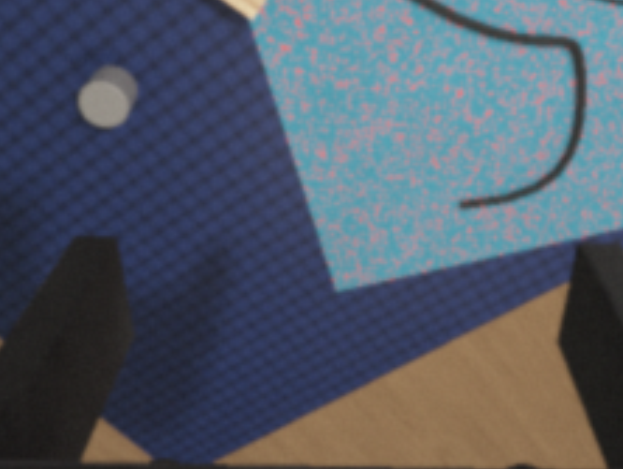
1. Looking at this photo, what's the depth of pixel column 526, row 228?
Depth: 0.463 meters.
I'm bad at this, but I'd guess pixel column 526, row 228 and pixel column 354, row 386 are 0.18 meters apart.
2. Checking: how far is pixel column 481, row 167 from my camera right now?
Estimated at 0.437 meters.
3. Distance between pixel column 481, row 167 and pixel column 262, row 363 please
It's about 0.221 meters.
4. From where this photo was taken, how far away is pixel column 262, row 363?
The camera is 0.53 meters from pixel column 262, row 363.
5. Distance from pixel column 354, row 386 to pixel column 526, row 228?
The distance is about 0.183 meters.
